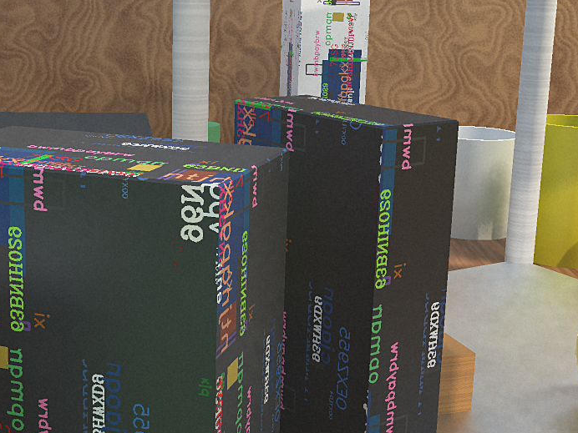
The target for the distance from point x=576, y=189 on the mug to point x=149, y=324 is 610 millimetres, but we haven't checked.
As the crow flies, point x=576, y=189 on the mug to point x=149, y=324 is 593 millimetres.
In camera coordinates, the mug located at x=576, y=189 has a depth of 795 millimetres.
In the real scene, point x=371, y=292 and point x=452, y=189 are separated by 52 millimetres, point to point.
